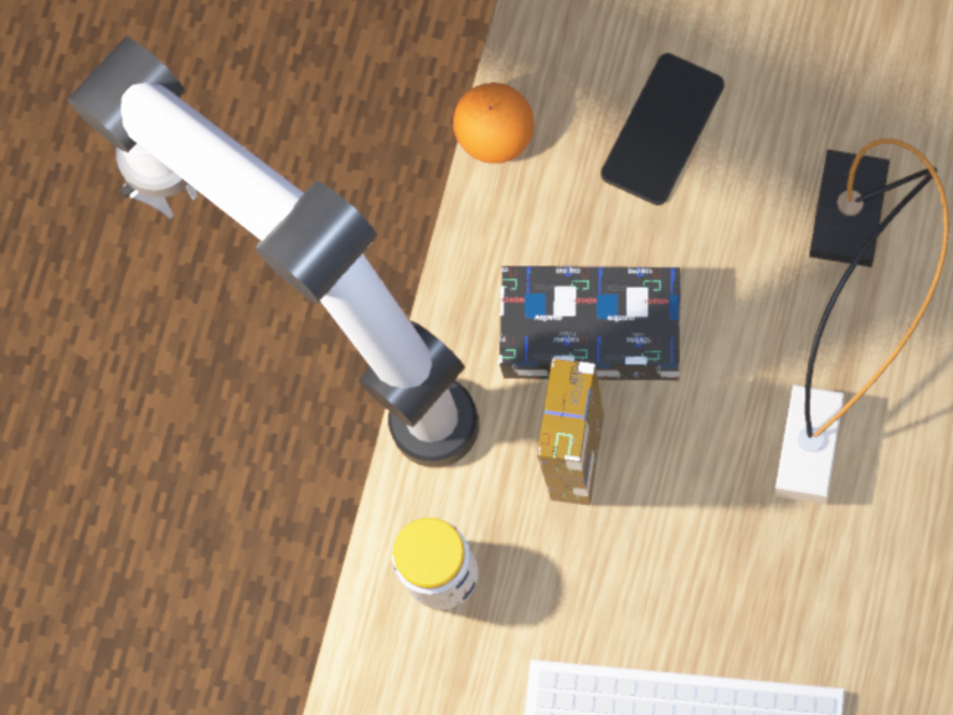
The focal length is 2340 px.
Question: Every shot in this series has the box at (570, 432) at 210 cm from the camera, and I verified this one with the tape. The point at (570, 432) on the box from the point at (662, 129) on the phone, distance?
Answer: 41 cm

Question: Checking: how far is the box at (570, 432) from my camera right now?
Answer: 210 cm

